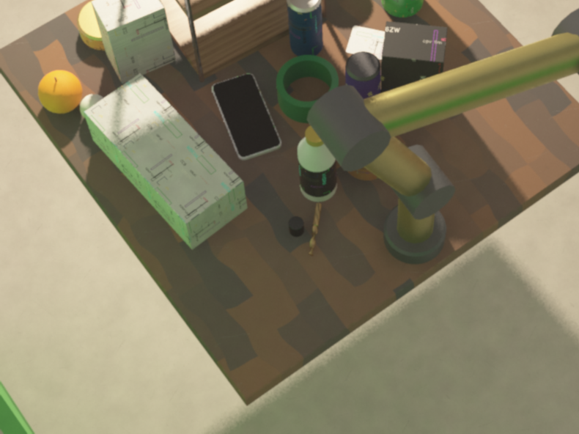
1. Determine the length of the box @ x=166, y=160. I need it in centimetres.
26 cm
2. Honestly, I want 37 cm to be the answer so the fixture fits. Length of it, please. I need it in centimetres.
26 cm
